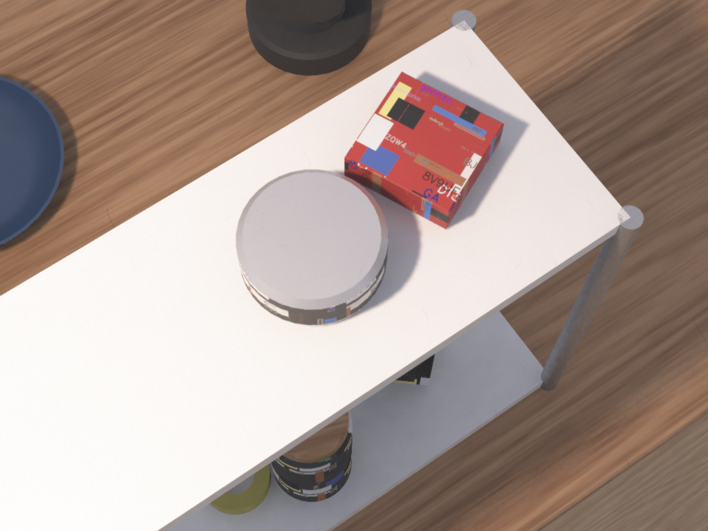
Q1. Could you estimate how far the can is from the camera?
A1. 0.694 metres

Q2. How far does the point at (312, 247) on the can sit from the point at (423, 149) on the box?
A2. 0.092 metres

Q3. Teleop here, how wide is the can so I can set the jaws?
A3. 0.084 metres

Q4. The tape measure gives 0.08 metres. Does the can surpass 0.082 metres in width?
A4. no

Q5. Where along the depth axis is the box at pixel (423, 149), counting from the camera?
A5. 0.697 metres

